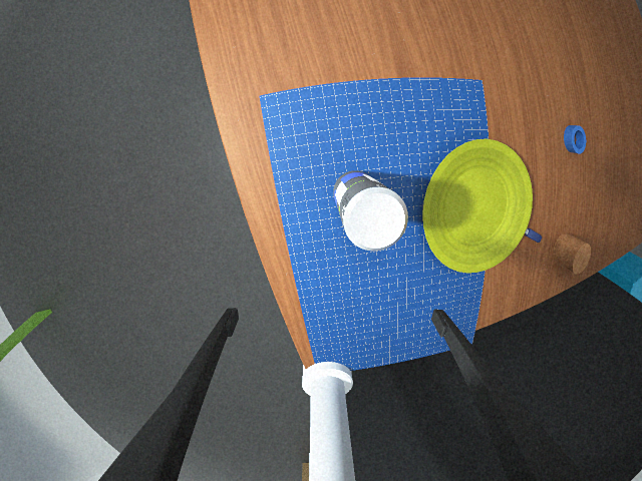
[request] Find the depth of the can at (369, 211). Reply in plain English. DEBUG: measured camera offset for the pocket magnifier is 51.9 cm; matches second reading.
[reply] That's 20.4 cm.
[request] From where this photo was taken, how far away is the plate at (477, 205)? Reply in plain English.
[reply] Close to 33.6 cm.
